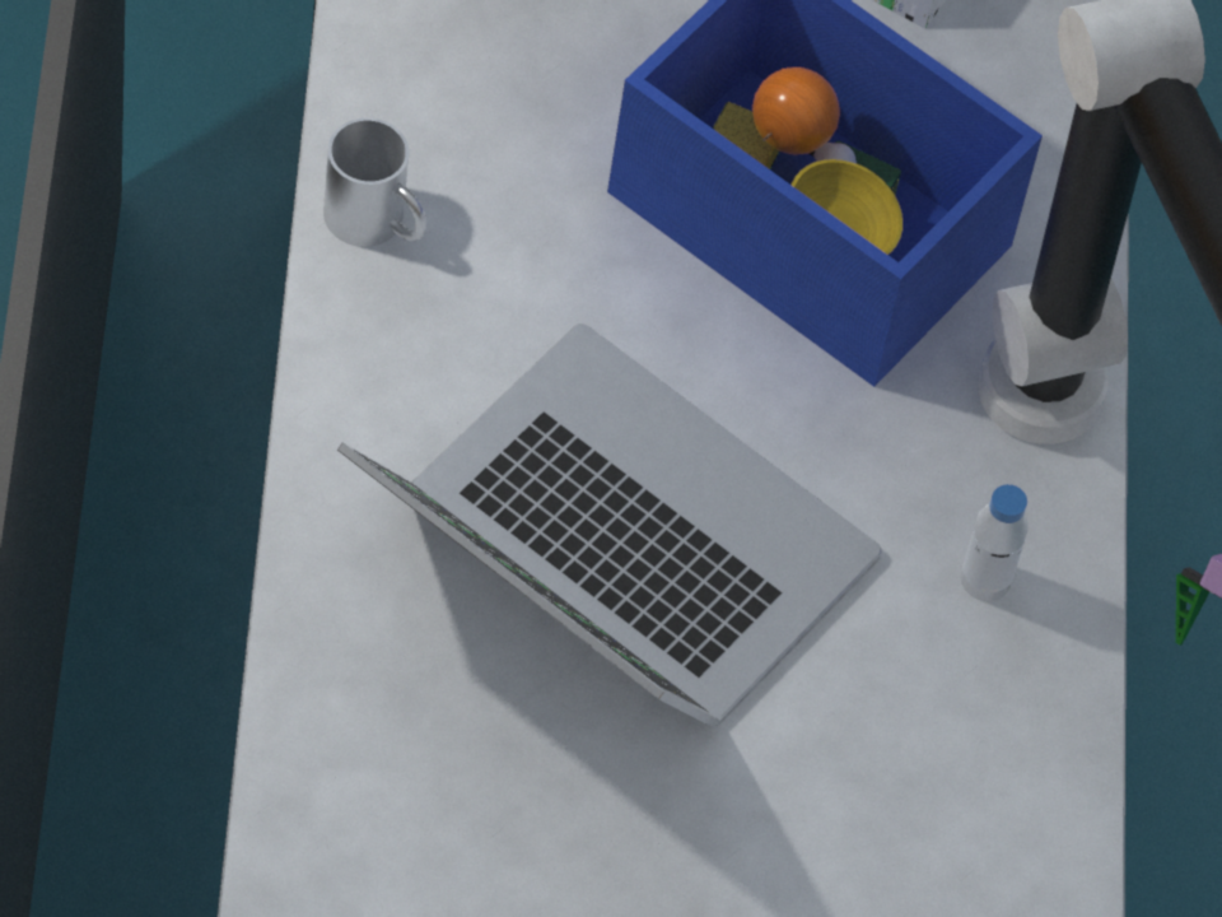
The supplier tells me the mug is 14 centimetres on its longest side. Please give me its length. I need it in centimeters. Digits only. 14
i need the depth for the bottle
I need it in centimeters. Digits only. 547
